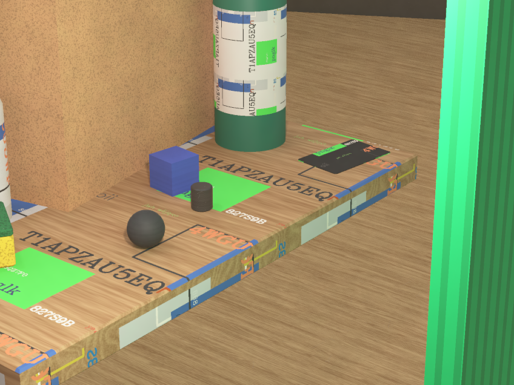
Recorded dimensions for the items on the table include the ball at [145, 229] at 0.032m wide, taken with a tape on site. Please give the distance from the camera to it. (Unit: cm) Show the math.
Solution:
True span = 3.2 cm, as given
Edges: (126, 228), (164, 228)
Apparent span = 164 - 126 = 38 px
Focal length ≈ 1150 px
Depth = focal length × true span / apparent span = 1150 × 3.2 / 38 = 96.8 cm
